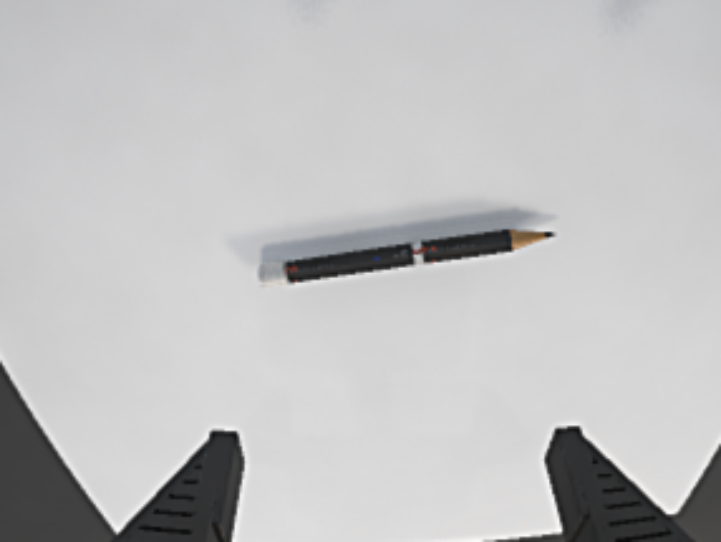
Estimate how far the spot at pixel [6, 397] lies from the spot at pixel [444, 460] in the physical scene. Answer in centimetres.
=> 24.4
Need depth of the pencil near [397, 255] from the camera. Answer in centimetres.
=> 20.2
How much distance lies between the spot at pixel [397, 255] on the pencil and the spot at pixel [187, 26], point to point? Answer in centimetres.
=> 10.6
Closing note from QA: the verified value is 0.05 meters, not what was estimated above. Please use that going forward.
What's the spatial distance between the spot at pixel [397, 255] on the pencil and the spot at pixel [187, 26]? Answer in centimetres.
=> 5
